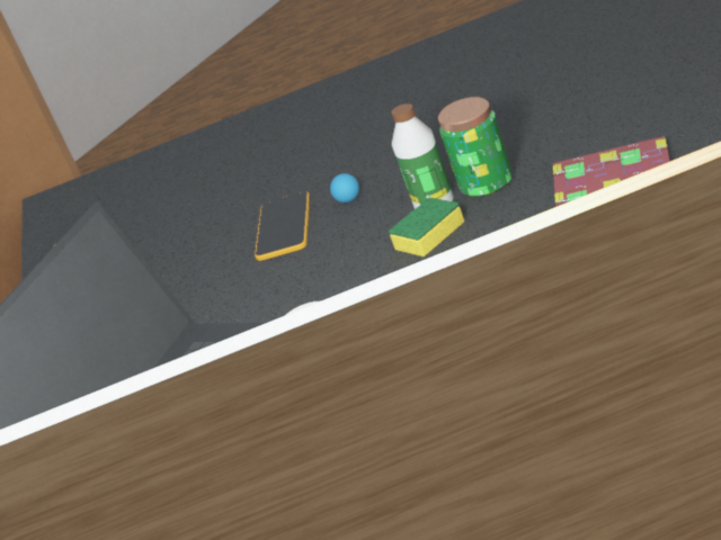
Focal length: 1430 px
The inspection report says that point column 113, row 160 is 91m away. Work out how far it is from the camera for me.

About 4.71m, going by the photo. Is 91m a typo?

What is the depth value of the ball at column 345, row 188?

It's roughly 2.085m from the lens.

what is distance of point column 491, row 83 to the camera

Maybe 2.291m.

